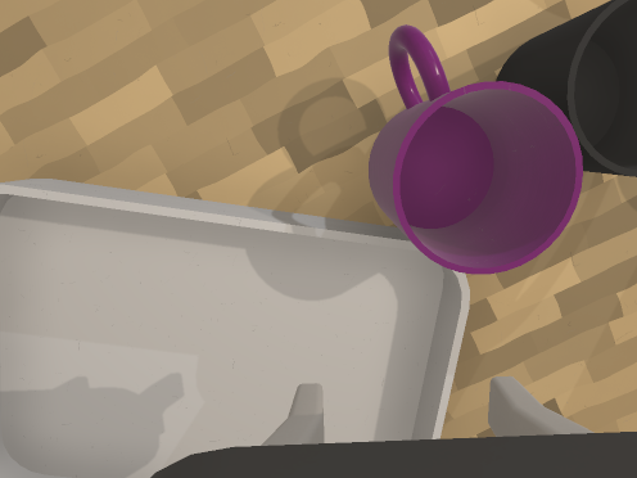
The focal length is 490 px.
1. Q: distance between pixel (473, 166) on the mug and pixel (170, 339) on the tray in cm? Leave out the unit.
22.7
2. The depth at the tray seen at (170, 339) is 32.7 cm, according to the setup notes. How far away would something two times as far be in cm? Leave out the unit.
65.4
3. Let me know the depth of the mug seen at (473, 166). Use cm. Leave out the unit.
30.4
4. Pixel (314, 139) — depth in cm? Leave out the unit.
30.5
